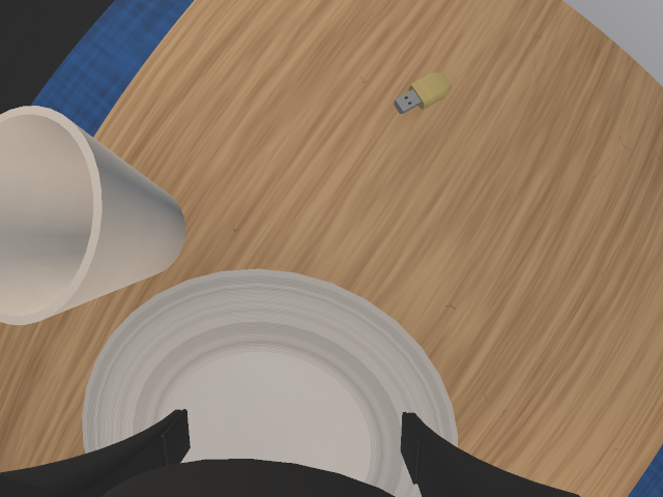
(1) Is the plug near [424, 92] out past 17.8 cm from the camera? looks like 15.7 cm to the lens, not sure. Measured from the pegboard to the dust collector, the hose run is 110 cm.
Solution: Yep
